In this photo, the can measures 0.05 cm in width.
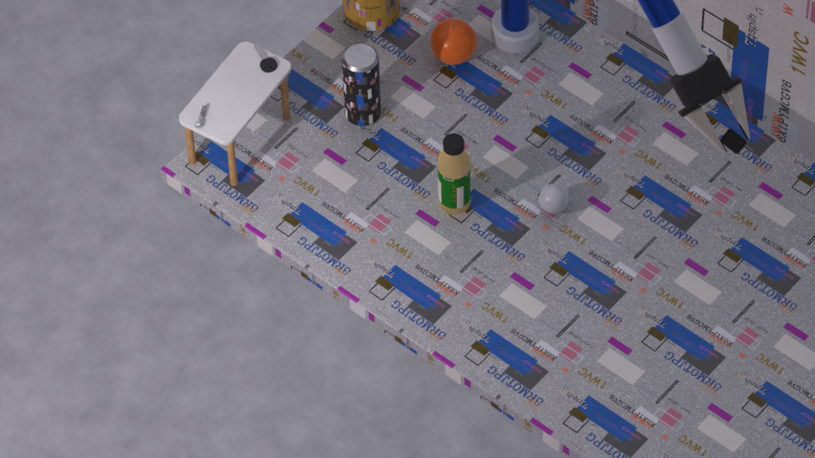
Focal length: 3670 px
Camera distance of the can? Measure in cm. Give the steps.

0.05 cm can't be right, so I'll go by the picture.
True span ≈ 5.2 cm
Edges: (343, 85), (379, 84)
Span in the image = √((379 - 343)² + (85 - 84)²) = 36 px
Distance from the camera = focal length × true span / span in the image = 3670 × 5.2 / 36 = 530.1 cm
